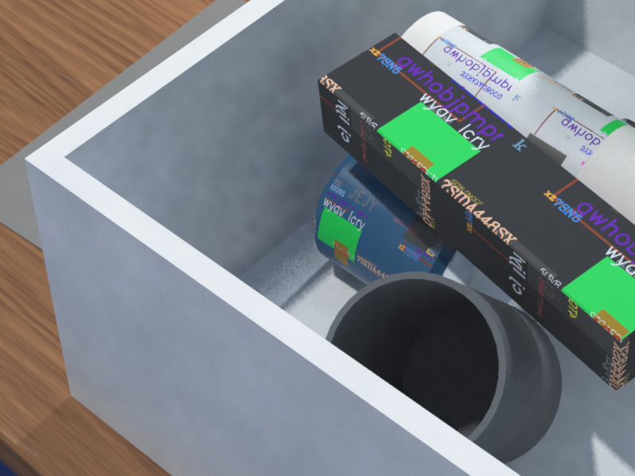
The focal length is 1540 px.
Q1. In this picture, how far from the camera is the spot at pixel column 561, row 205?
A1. About 665 millimetres

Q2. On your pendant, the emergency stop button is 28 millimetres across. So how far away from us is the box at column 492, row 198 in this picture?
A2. About 671 millimetres

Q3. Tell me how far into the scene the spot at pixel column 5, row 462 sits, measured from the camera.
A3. About 780 millimetres

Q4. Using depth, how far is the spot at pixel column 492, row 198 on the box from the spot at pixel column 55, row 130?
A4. About 332 millimetres

